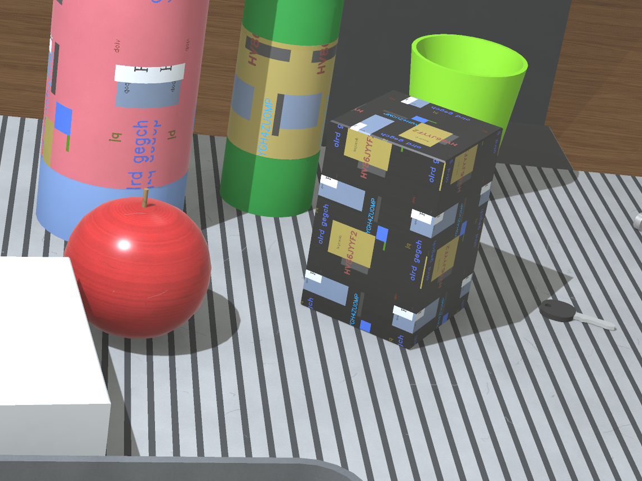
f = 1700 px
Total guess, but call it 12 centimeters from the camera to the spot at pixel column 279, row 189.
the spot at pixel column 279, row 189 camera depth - 106 centimeters.
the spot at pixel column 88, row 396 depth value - 75 centimeters.
